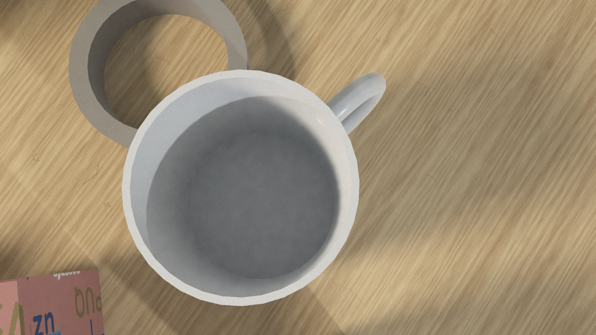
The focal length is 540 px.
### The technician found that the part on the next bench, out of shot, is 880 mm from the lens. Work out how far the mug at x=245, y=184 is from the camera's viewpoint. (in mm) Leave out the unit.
302

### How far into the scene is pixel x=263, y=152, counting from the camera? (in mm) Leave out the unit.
304

